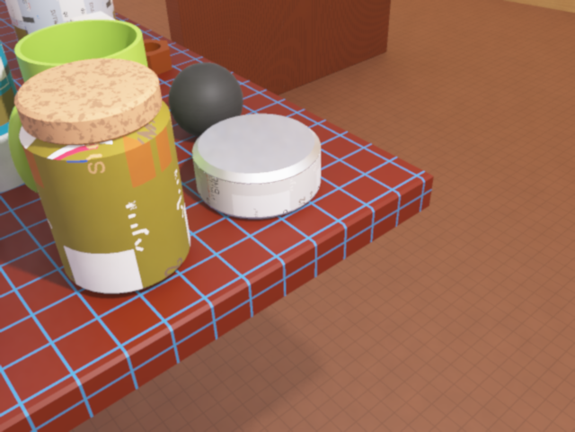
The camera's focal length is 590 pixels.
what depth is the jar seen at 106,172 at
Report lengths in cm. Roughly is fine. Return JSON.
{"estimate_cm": 28}
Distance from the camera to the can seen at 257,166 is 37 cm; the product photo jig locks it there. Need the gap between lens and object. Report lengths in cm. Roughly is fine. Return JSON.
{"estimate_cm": 37}
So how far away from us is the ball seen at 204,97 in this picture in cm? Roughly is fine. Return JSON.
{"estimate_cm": 43}
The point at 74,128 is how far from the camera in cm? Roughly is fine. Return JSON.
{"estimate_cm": 27}
